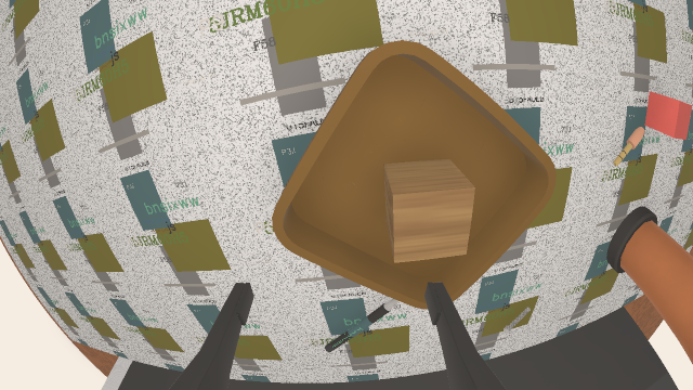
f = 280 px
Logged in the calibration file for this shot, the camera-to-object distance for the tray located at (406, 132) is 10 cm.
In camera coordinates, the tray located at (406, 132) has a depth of 10 cm.
